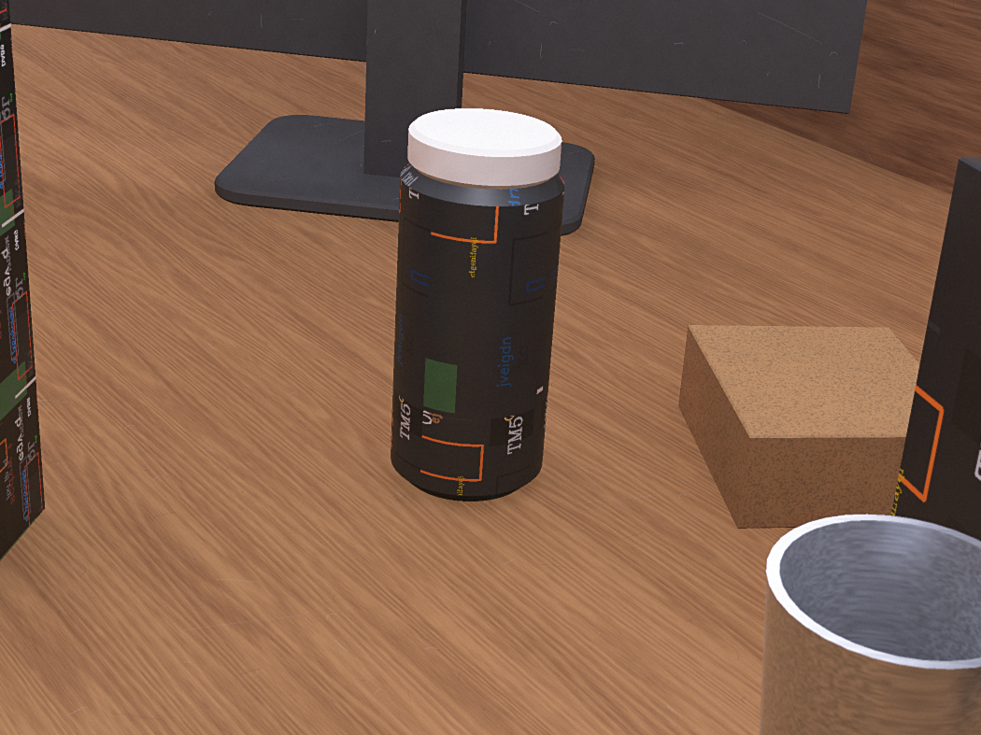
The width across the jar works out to 6 cm.
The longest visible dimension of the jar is 15 cm.
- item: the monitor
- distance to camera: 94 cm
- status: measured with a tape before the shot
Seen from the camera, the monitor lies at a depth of 94 cm.
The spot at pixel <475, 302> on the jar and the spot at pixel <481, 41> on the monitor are 40 cm apart.
